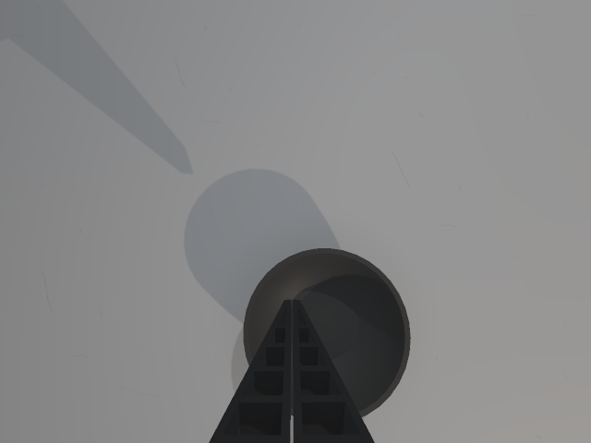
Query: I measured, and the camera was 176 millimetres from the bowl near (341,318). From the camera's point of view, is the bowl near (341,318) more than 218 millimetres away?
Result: No.
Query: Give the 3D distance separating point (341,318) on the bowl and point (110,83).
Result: Straight line: 256 millimetres.
